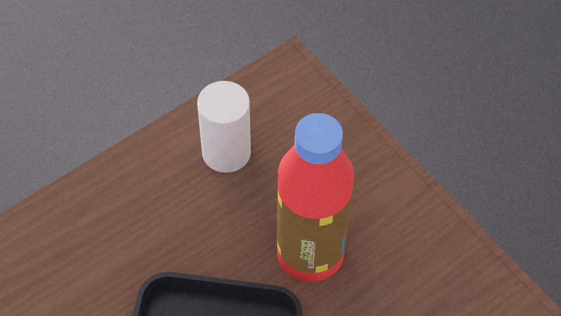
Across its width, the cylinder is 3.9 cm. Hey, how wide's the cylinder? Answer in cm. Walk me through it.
True span = 3.9 cm (as stated)
Answer: 3.9 cm
